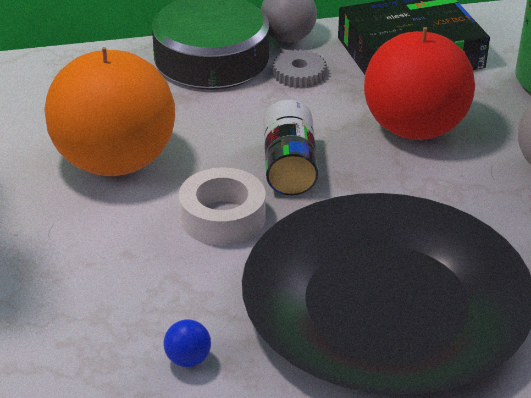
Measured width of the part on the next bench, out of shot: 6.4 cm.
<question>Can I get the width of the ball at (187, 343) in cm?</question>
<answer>2.5 cm</answer>
